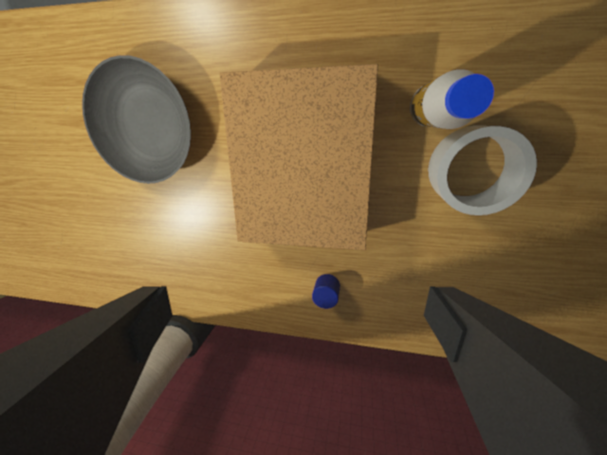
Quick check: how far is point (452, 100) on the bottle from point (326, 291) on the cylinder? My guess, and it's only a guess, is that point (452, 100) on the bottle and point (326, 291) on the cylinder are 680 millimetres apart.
About 283 millimetres.

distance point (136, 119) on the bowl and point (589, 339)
About 715 millimetres.

